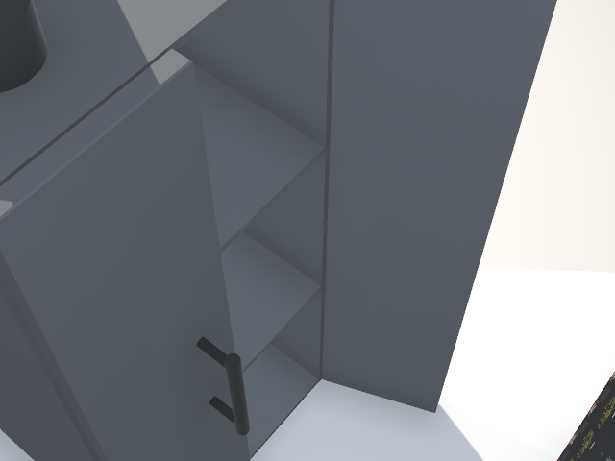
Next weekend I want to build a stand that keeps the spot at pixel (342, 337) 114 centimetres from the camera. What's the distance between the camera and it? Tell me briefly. 89 centimetres from the camera.
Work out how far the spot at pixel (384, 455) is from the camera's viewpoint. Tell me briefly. It's roughly 94 centimetres from the lens.
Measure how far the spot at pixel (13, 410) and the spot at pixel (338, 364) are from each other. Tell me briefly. Around 33 centimetres.
